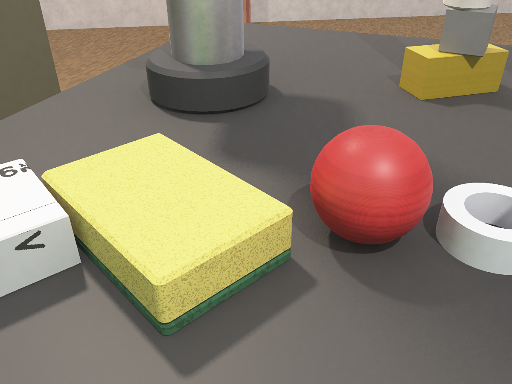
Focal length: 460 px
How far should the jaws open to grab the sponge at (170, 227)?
78 millimeters

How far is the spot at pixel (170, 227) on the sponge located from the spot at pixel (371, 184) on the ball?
88 millimeters

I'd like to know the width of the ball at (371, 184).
55 millimeters

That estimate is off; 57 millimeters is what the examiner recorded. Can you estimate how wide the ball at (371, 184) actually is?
57 millimeters

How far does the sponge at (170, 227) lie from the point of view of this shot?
204 millimeters

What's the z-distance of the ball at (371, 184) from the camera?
205 millimeters

